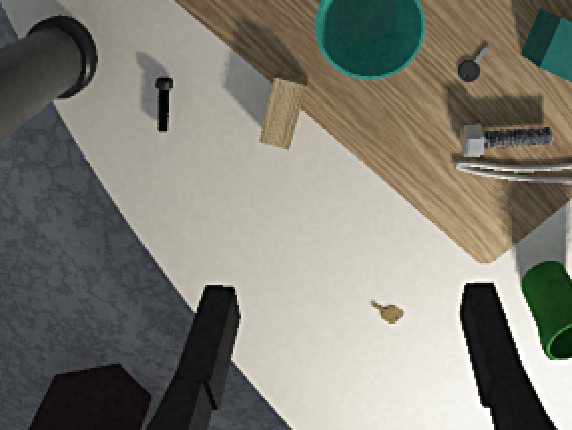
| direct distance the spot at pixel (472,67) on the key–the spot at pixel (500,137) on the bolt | 0.078 metres |
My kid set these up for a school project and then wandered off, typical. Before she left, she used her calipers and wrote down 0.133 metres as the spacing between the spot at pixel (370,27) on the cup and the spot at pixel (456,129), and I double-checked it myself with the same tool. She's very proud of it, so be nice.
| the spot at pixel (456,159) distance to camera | 0.456 metres |
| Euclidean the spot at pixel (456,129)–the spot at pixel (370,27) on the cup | 0.133 metres |
